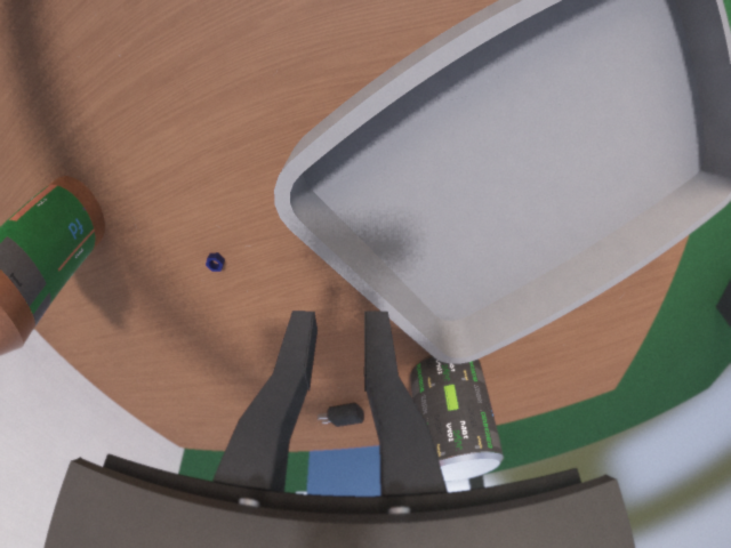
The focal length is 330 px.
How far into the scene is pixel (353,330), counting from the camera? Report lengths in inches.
The depth is 11.1 in.
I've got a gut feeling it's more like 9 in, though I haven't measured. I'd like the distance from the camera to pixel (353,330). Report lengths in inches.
Depth: 11.1 in.
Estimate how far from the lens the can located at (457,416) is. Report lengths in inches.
About 9.7 in from the camera.
